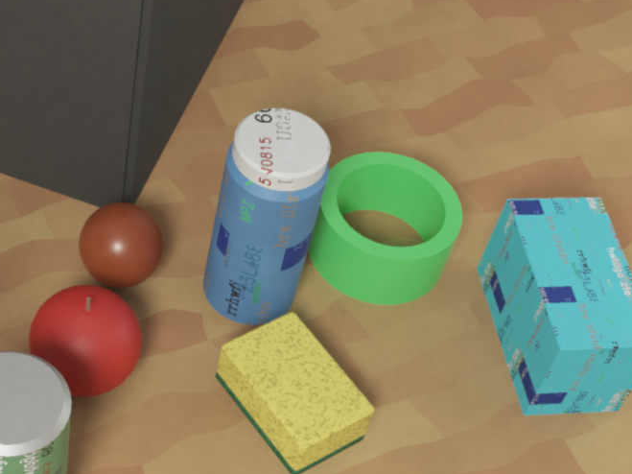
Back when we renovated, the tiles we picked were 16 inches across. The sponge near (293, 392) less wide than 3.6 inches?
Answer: Yep
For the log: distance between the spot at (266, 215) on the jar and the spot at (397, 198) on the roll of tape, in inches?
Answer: 7.4 inches
